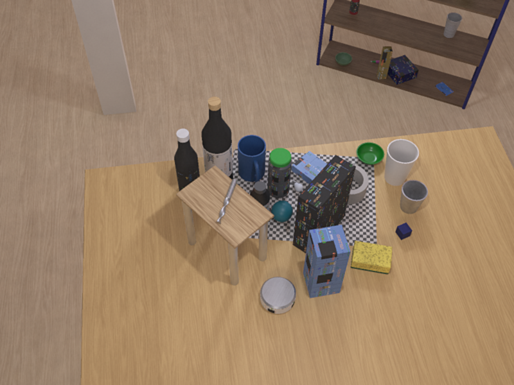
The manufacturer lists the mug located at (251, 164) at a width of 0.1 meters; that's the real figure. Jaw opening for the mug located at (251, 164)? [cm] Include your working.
Physical size = 10.0 cm (given)
Answer: 10.0 cm
